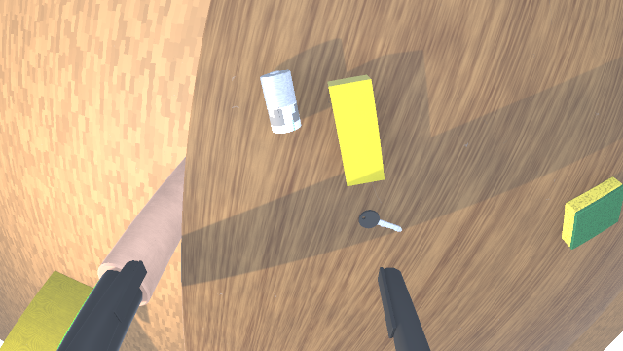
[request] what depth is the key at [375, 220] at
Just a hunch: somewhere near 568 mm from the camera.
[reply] The range from the camera to the key at [375, 220] is 330 mm.
